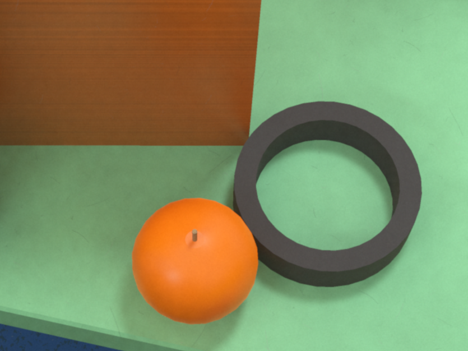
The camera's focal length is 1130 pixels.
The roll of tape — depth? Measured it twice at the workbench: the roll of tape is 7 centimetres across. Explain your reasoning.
Actual size: about 7.0 cm (as stated)
Edges: (234, 175), (417, 212)
Size in pixels = sqrt((417 - 234)^2 + (212 - 175)^2) = 187 px
Depth = focal length * actual size / size in pixels = 1130 * 7.0 / 187 = 42.3 cm
